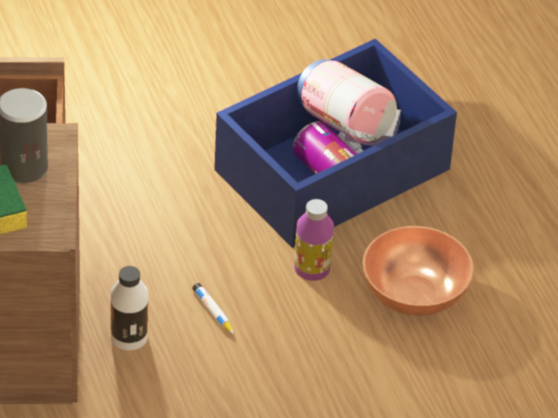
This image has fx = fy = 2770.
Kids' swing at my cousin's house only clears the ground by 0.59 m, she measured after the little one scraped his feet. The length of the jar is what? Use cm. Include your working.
Depth ≈ 414.5 cm
Endpoints: (303, 74), (390, 126)
Size in pixels = √((390 − 303)² + (126 − 74)²) = 101 px
Actual size = depth × size in pixels ÷ focal length = 414.5 × 101 ÷ 2770 = 15.1 cm
